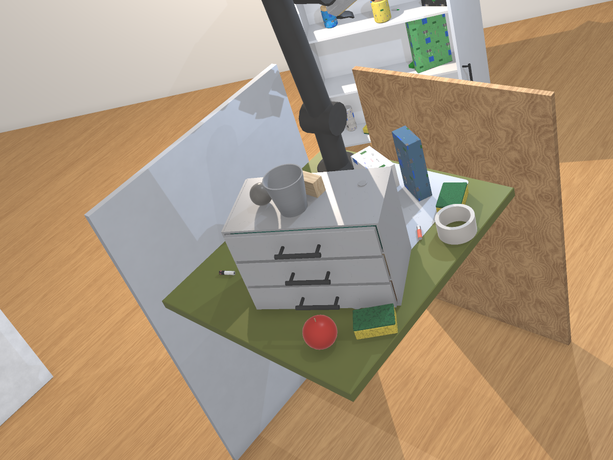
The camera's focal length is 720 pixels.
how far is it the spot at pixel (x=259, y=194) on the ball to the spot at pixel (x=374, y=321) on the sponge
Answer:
37 centimeters
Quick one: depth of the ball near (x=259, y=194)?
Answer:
159 centimeters
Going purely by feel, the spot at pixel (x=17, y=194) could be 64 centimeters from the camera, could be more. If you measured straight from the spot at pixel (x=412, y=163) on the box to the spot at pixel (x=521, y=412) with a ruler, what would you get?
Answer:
99 centimeters
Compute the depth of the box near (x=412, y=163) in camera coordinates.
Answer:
180 centimeters
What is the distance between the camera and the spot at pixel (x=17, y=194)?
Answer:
431 centimeters
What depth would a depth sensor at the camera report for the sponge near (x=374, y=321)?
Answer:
156 centimeters
